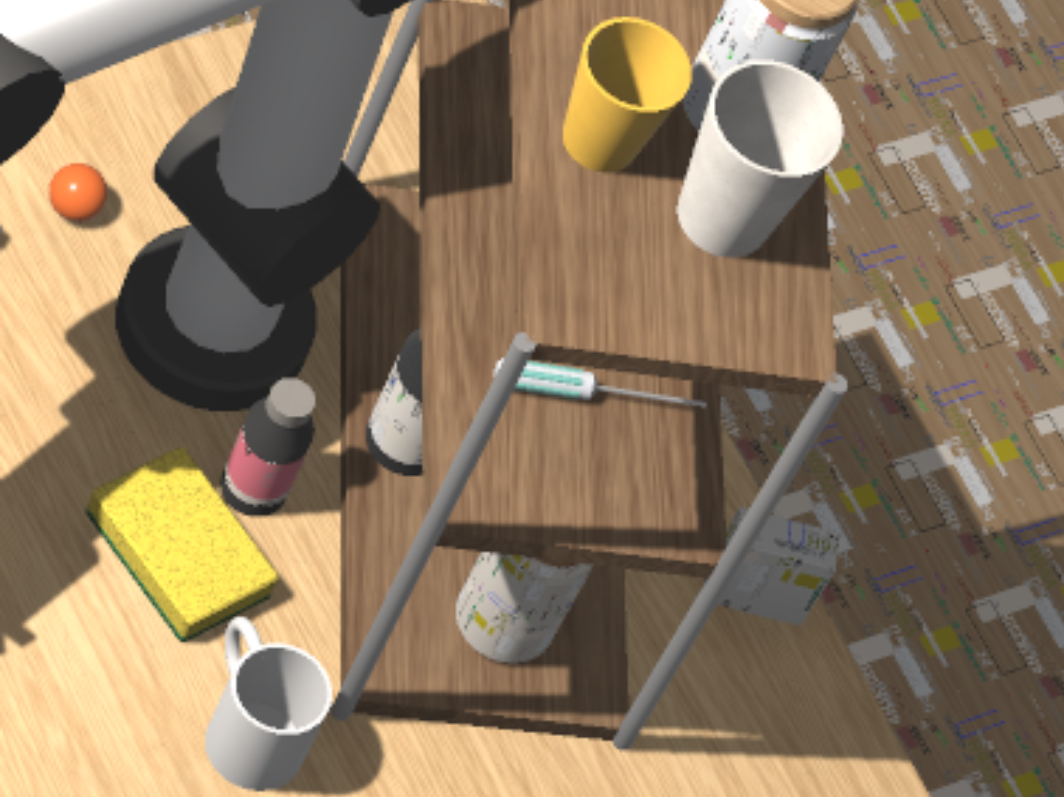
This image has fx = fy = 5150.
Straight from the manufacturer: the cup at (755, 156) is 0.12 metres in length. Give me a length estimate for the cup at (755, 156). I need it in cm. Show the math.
Real size = 12.0 cm (from the question)
So the length is 12.0 cm.
